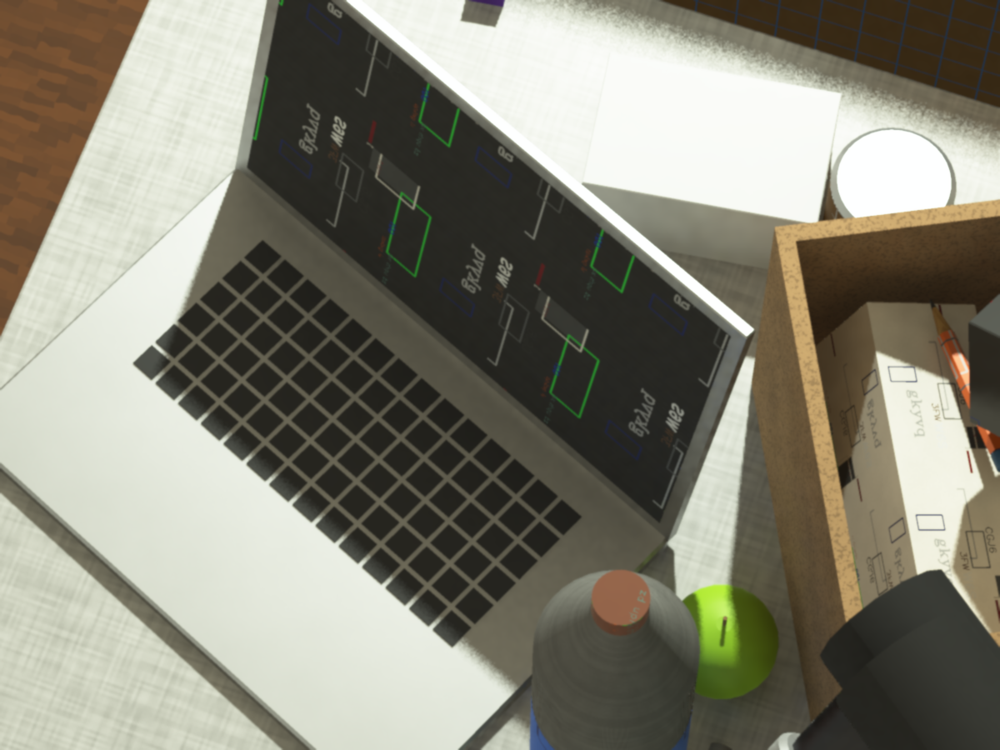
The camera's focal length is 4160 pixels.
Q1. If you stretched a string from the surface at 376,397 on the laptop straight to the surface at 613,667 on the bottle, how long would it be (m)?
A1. ~0.39 metres.

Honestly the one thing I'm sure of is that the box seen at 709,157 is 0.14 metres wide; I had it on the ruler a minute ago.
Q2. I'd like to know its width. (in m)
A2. 0.14 metres.

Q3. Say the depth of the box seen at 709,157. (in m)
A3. ~2.44 metres.

